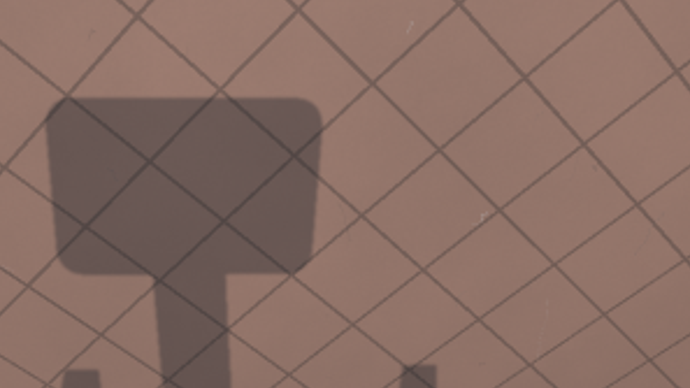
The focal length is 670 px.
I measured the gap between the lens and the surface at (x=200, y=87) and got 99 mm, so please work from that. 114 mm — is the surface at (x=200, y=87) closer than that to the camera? yes
